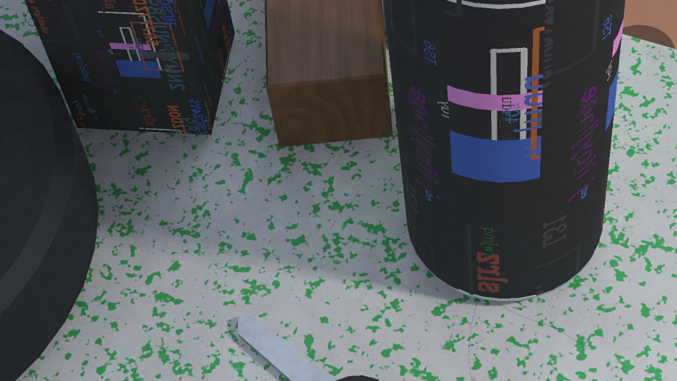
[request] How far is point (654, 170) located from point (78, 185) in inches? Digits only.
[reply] 6.2
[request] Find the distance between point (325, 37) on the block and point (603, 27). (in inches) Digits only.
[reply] 4.6
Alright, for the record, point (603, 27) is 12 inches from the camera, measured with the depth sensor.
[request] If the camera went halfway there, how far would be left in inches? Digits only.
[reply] 6
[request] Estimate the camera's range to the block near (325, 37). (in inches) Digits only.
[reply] 16.1
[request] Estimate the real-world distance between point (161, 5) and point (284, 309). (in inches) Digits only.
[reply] 3.5
